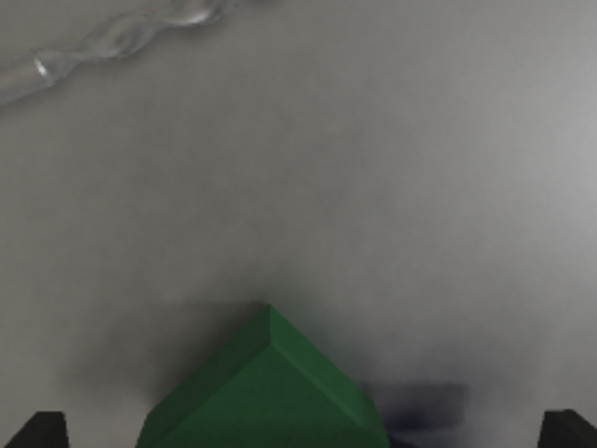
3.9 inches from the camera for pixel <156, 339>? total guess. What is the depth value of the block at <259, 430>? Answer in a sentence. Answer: The z-distance from the camera to the block at <259, 430> is 3.9 inches.
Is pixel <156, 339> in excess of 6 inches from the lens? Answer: No
